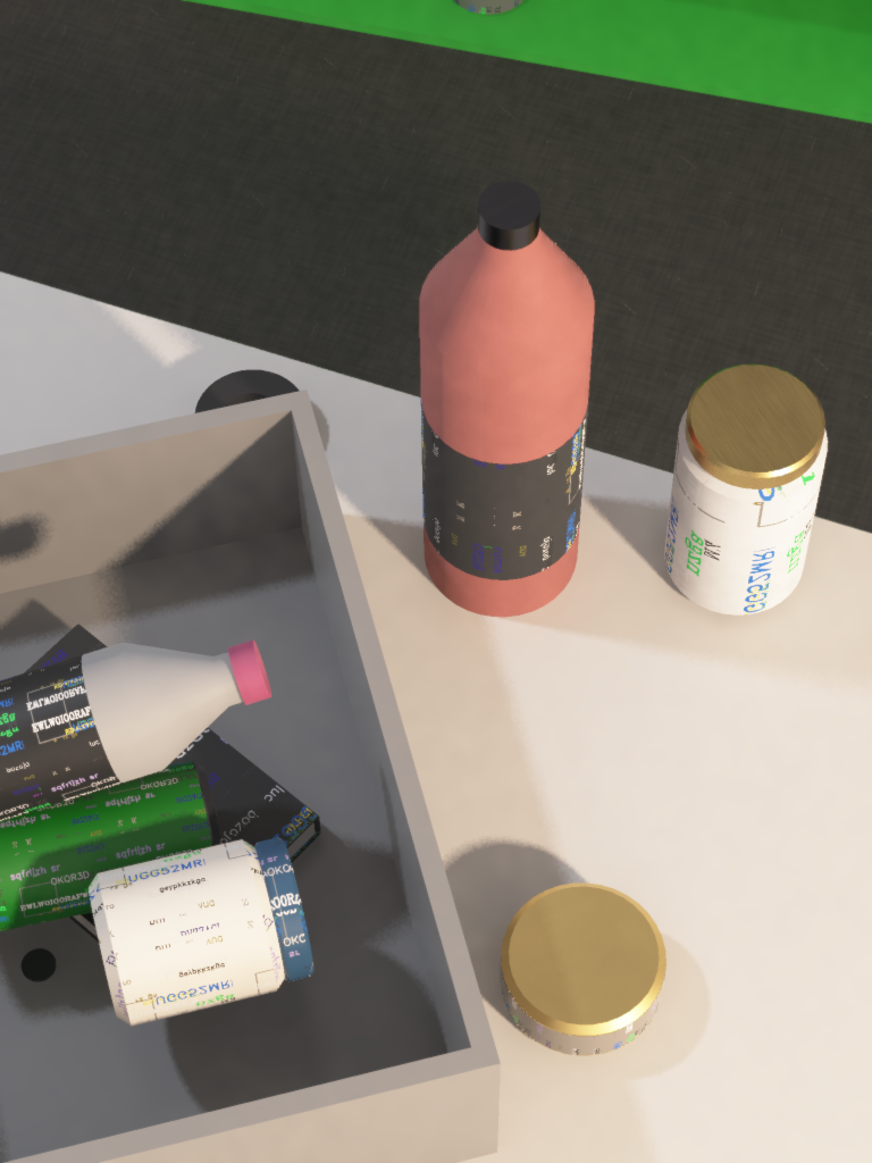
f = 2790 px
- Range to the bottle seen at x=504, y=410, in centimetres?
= 140
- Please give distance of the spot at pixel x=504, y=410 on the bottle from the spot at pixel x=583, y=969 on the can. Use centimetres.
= 29
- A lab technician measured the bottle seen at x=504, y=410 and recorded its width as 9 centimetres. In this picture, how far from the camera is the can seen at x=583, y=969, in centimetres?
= 150
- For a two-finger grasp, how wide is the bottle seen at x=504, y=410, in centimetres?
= 9
